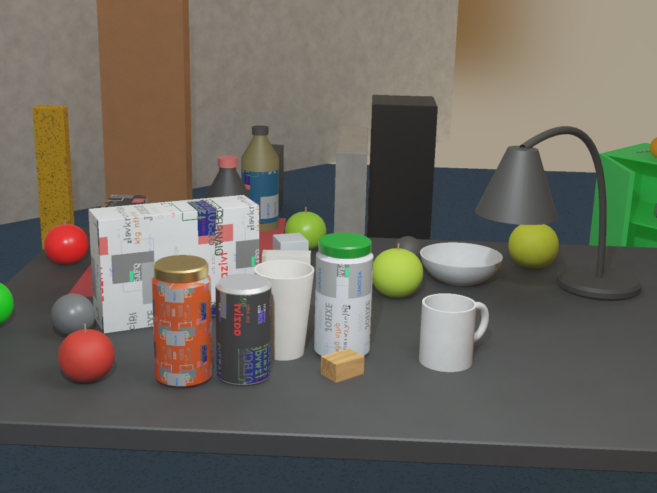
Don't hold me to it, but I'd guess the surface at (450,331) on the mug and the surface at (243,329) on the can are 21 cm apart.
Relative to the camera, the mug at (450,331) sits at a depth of 117.2 cm.
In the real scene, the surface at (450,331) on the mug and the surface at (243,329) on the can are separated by 25.6 cm, point to point.
